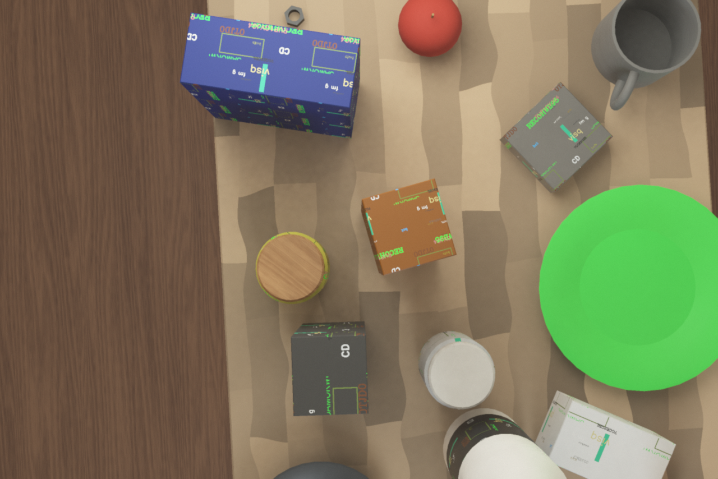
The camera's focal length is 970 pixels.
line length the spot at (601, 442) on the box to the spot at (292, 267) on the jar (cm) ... 35.3
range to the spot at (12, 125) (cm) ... 168.3
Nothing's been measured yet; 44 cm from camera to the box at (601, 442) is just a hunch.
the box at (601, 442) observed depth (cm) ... 96.2
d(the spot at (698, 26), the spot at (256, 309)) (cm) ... 53.9
